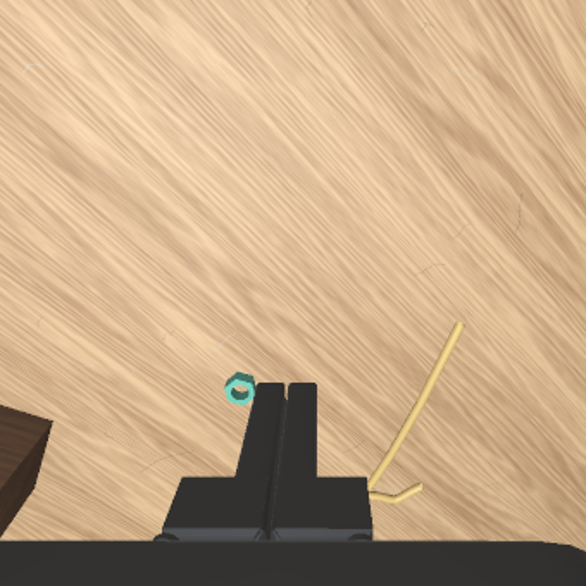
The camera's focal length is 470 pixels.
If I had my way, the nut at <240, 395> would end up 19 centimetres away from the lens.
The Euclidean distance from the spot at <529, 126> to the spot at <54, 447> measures 26 centimetres.
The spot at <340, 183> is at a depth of 19 centimetres.
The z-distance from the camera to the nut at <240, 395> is 22 centimetres.
